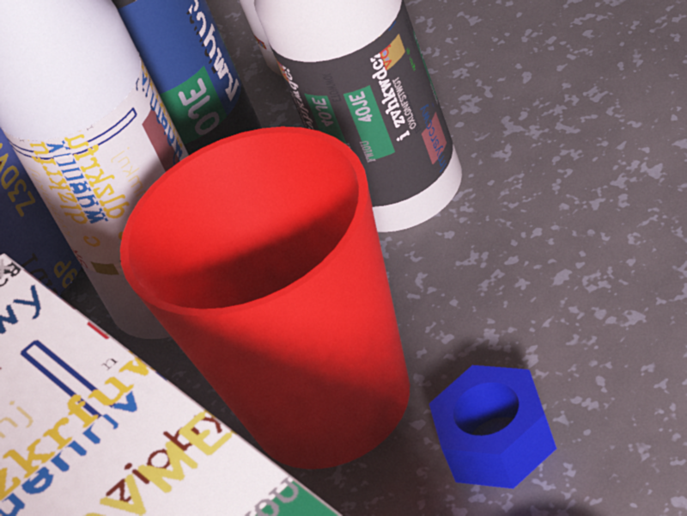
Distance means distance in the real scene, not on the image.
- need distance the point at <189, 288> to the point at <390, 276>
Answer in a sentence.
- Between the point at <189, 288> and the point at <390, 276>, the distance is 4 inches.
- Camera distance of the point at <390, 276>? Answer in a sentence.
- Seen from the camera, the point at <390, 276> lies at a depth of 28.5 inches.
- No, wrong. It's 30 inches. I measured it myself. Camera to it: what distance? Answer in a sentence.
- The point at <390, 276> has a depth from the camera of 30 inches.
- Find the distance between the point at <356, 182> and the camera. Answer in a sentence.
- The range from the camera to the point at <356, 182> is 25.7 inches.
